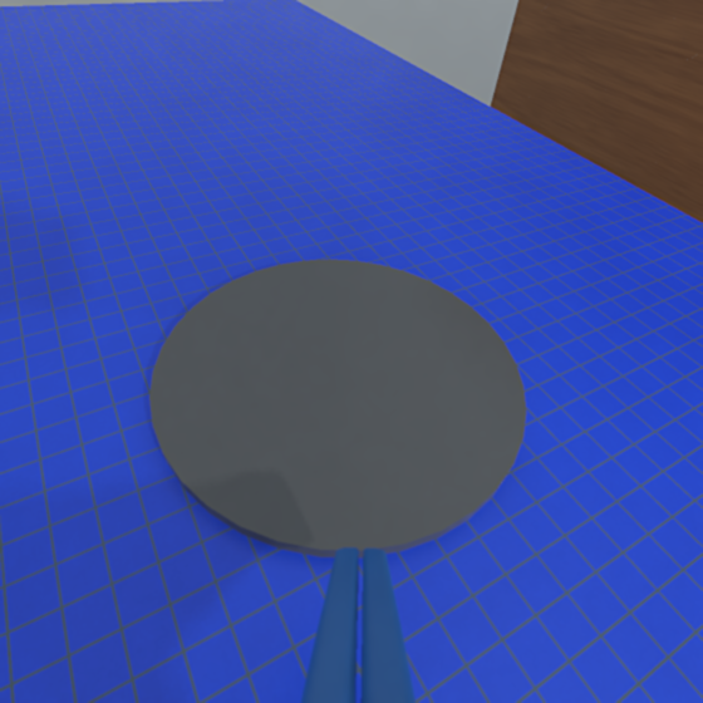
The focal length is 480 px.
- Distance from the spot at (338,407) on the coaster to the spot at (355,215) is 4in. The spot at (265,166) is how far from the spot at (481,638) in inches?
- ~7.9in.
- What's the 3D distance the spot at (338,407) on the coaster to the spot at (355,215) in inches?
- 4in.
